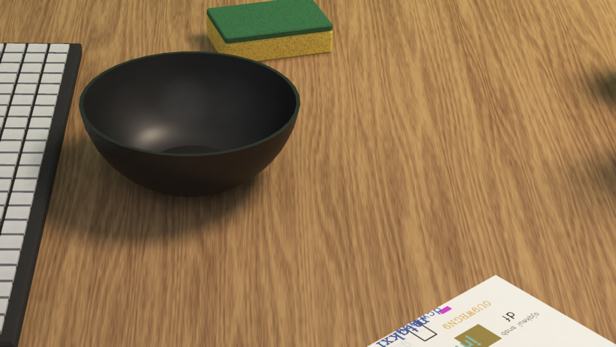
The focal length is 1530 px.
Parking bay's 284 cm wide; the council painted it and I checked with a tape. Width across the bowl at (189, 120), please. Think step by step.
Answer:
Depth ≈ 112.5 cm
Endpoints: (84, 124), (294, 124)
Apparent size = 294 - 84 = 210 px
Real size = depth · apparent size / focal length = 112.5 · 210 / 1530 = 15.4 cm
